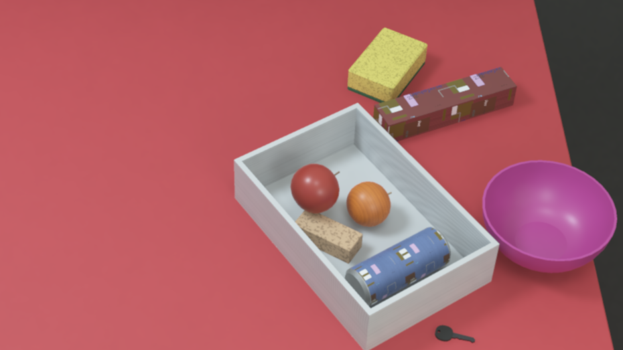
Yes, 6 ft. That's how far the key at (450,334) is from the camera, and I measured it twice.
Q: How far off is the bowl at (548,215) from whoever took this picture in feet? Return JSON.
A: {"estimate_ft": 6.5}
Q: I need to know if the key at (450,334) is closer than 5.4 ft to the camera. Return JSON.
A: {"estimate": false}
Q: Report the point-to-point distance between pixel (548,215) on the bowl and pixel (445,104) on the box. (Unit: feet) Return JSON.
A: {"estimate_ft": 0.9}
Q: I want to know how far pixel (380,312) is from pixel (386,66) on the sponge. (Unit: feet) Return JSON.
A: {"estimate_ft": 1.8}
